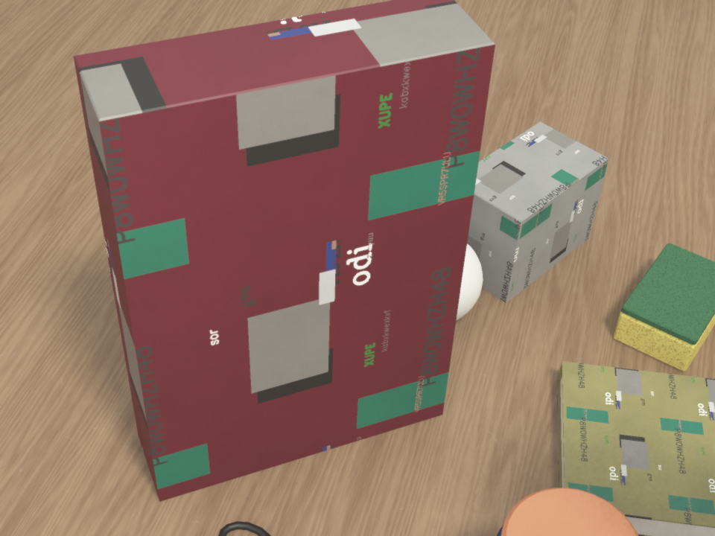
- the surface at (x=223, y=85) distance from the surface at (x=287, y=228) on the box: 0.091 m
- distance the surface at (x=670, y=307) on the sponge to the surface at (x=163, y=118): 0.421 m
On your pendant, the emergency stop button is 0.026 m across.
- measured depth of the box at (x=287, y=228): 0.541 m
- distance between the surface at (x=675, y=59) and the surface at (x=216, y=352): 0.658 m
